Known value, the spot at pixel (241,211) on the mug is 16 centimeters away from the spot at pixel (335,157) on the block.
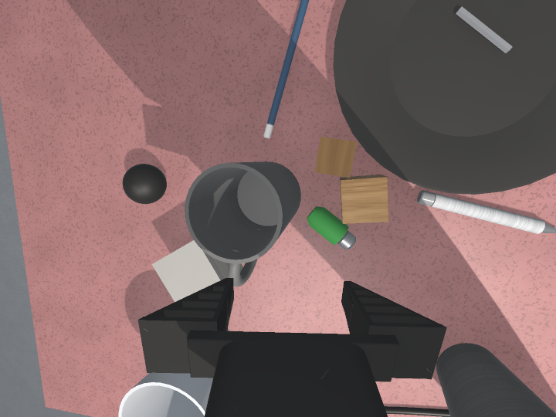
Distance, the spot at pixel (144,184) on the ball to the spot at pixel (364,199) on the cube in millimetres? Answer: about 296 millimeters
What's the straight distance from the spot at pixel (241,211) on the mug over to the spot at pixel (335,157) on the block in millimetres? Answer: 160 millimeters
